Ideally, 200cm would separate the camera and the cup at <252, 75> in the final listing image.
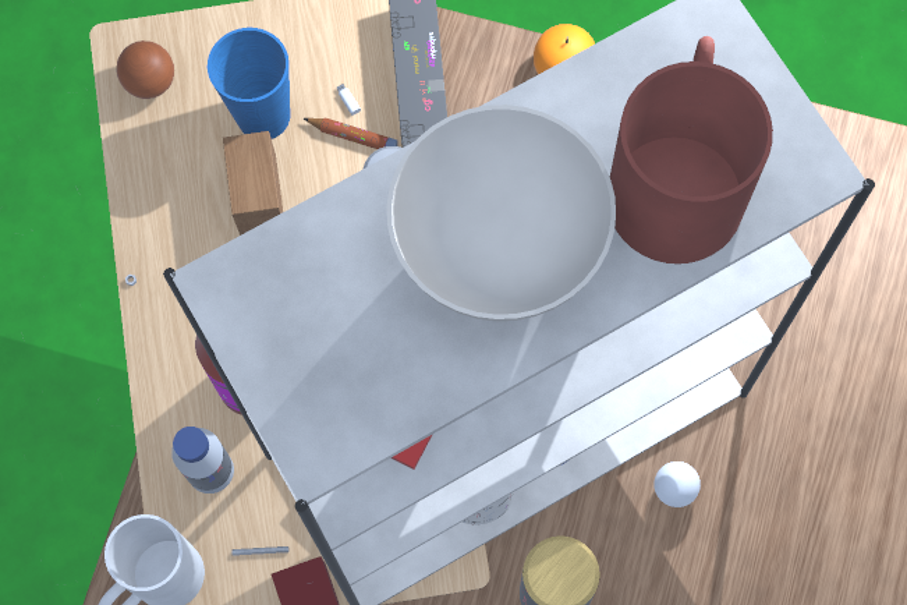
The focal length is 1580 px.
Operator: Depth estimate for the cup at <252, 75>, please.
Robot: 156.8cm
